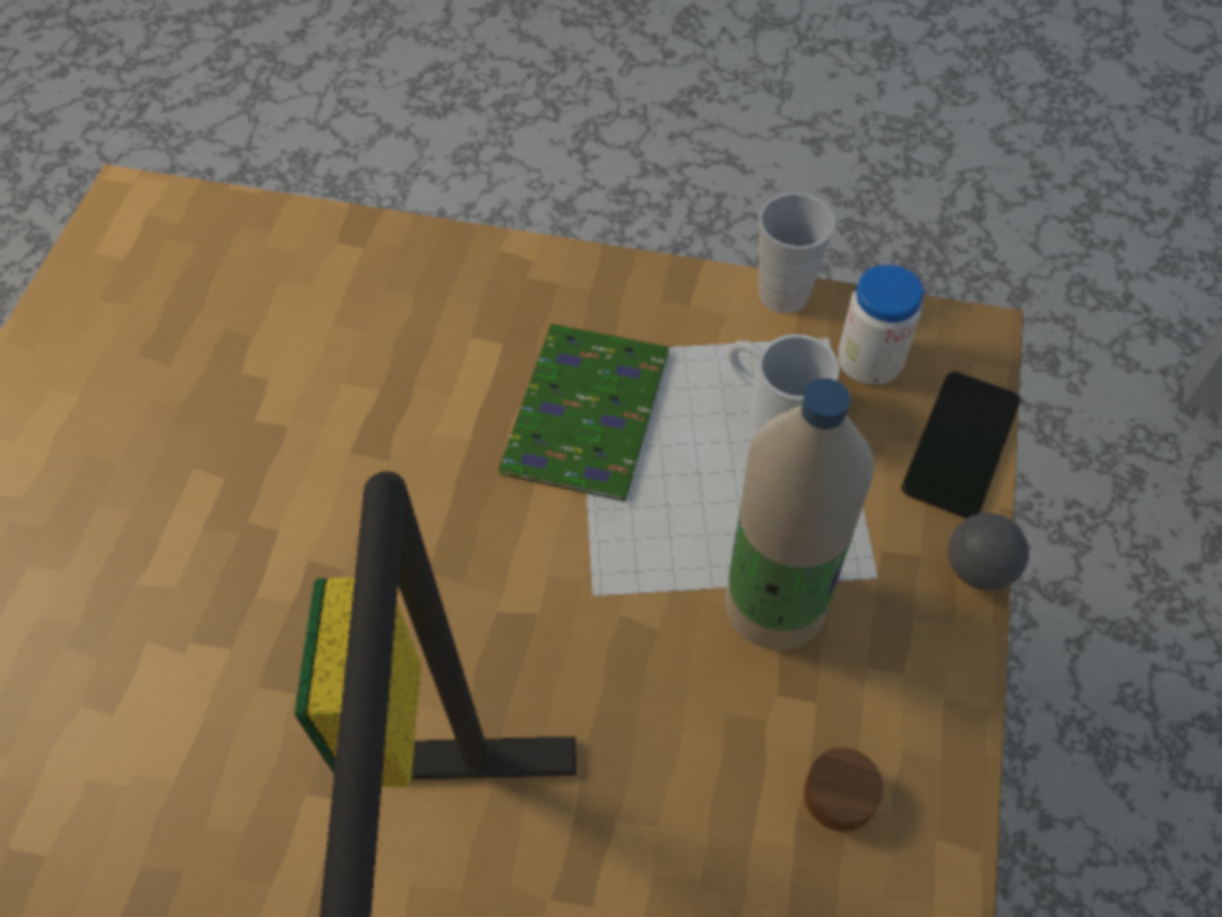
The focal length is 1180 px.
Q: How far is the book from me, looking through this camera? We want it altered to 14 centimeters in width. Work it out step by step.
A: True span ≈ 12.1 cm
Edges: (526, 394), (645, 428)
Apparent span = √((645 - 526)² + (428 - 394)²) = 124 px
Depth = focal length × true span / apparent span = 1180 × 12.1 / 124 = 115.1 cm
